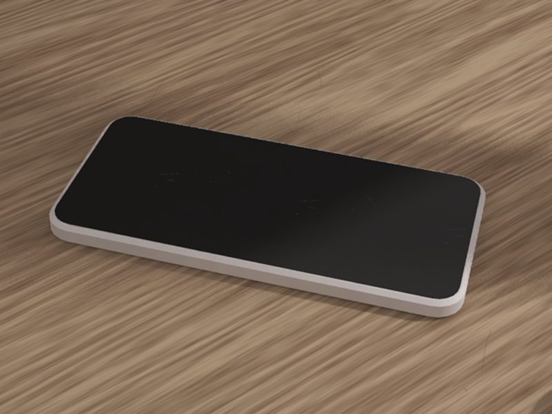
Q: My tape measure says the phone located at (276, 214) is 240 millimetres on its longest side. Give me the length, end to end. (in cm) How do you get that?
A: True size ≈ 24.0 cm (given)
Answer: 24.0 cm
